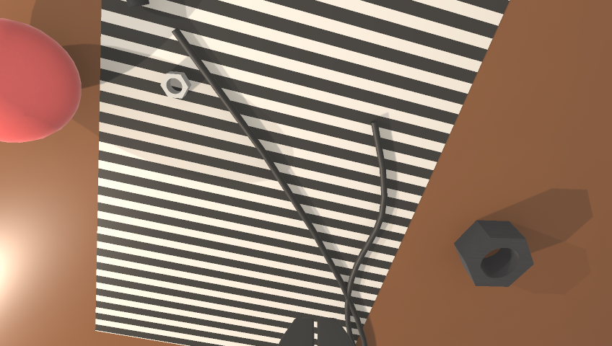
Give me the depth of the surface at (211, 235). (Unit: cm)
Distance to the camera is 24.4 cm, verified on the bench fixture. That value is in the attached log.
24.4 cm
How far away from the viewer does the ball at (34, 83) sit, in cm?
15.6 cm
